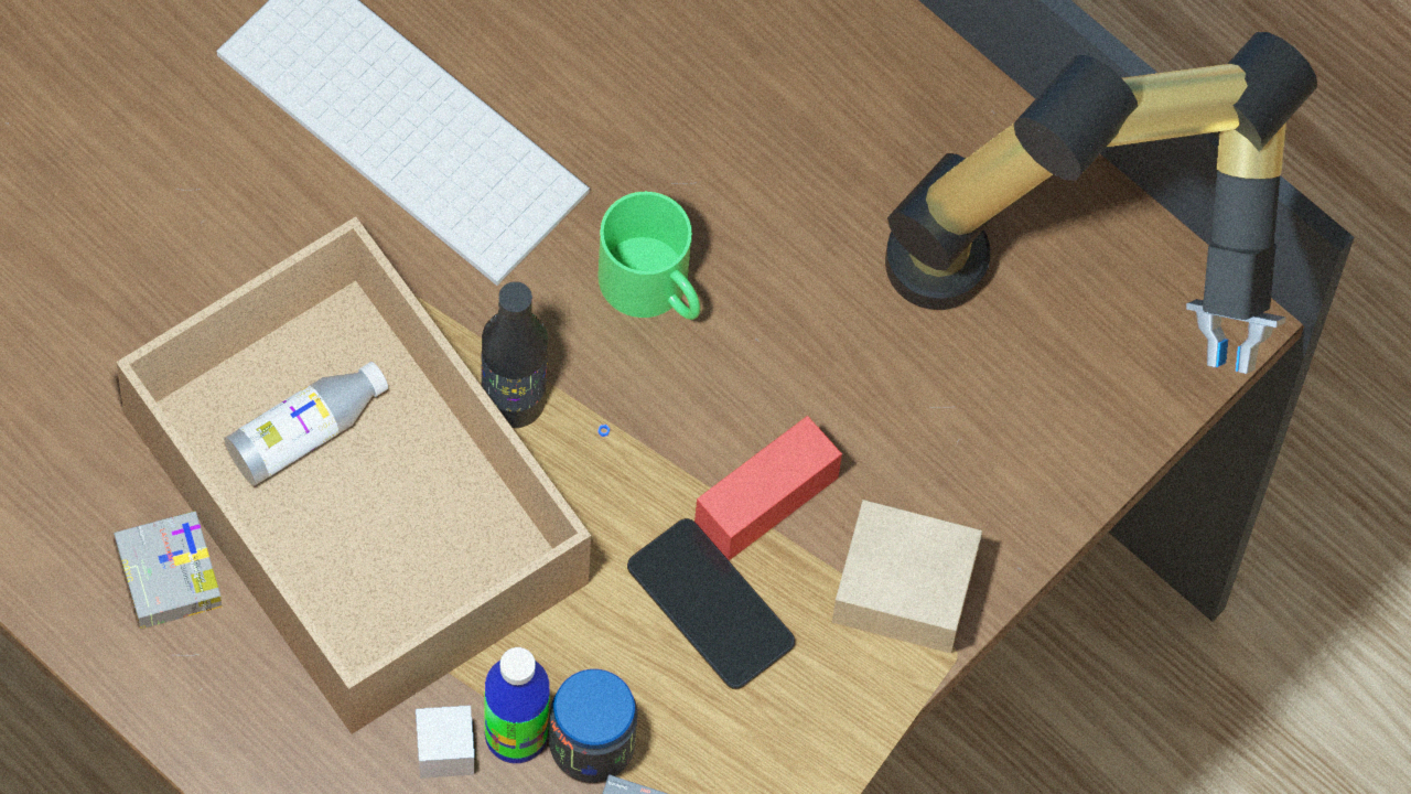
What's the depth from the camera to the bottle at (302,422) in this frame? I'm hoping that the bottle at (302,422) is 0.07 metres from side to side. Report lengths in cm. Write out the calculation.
Actual size ≈ 5.0 cm
Edge pixels: (294, 395), (323, 442)
Size in pixels = √((323 − 294)² + (442 − 395)²) = 55 px
Focal length ≈ 5530 px
Depth = focal length × actual size / size in pixels = 5530 × 5.0 / 55 = 502.7 cm
